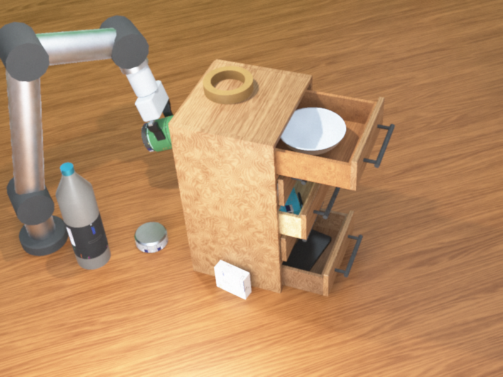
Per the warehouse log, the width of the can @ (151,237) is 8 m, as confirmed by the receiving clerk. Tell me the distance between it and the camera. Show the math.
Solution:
8 m can't be right, so I'll go by the picture.
Actual size ≈ 8.3 cm
Edge pixels: (135, 240), (167, 234)
Size in pixels = √((167 − 135)² + (240 − 234)²) = 33 px
Focal length ≈ 750 px
Depth = focal length × actual size / size in pixels = 750 × 8.3 / 33 = 188.6 cm
